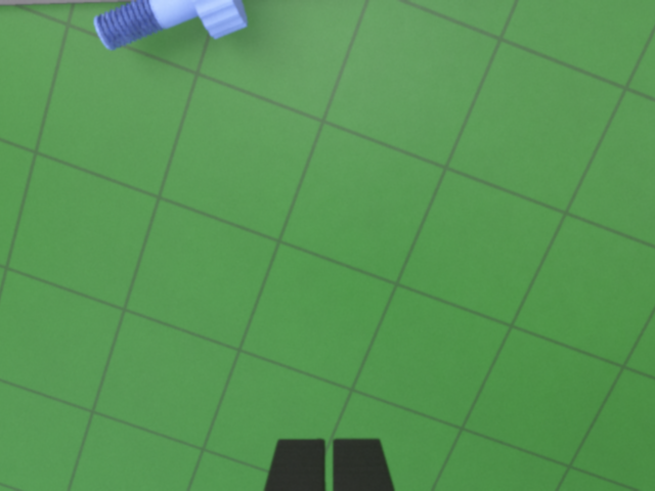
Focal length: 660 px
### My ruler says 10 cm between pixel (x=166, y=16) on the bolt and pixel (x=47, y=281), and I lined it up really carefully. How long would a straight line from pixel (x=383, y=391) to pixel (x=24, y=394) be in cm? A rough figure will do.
About 13 cm

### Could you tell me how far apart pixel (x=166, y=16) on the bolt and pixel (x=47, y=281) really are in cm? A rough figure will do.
10 cm

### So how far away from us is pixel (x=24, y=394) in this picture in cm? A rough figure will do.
About 23 cm

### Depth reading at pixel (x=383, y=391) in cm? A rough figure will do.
About 23 cm

